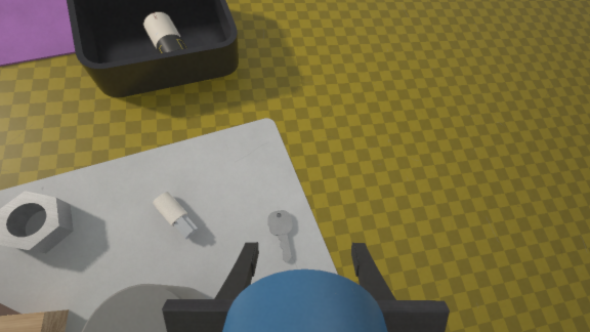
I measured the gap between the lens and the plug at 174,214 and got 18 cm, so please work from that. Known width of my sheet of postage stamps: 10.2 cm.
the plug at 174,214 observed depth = 18 cm
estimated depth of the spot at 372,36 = 26.5 cm
